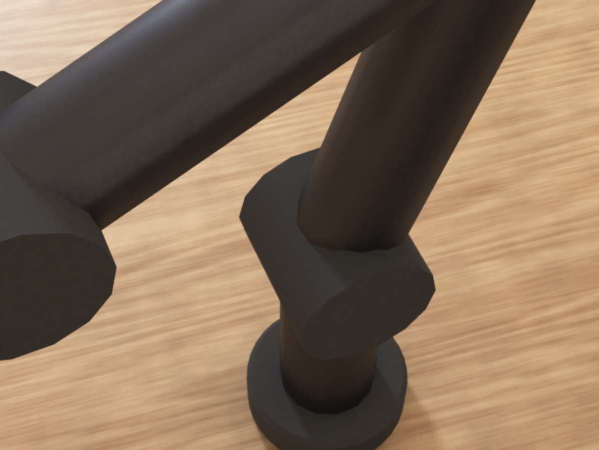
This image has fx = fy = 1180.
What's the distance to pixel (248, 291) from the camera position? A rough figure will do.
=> 39 in
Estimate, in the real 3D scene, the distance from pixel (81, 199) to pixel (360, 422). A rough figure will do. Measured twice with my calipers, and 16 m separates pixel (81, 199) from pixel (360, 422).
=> Roughly 16 in. The 16 m figure must have the wrong number or unit.
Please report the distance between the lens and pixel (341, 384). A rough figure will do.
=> 33 in
